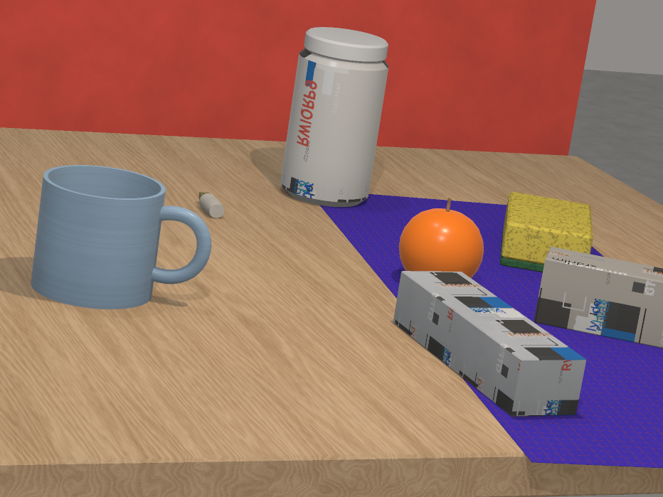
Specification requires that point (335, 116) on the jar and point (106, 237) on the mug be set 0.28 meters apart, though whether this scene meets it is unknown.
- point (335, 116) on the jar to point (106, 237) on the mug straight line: 0.37 meters
